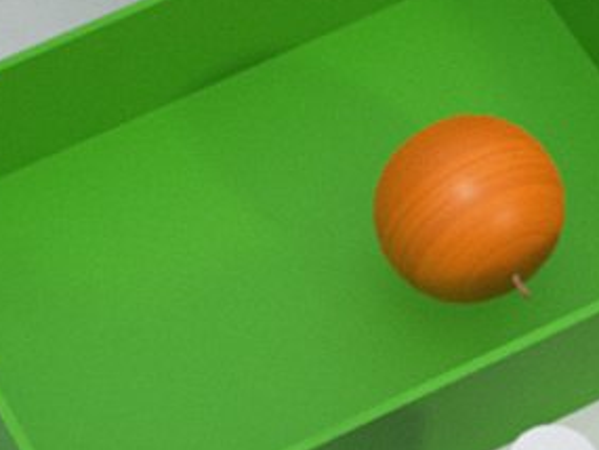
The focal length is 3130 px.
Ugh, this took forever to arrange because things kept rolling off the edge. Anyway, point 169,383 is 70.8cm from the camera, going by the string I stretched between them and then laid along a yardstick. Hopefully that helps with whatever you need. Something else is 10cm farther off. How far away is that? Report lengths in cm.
80.8cm

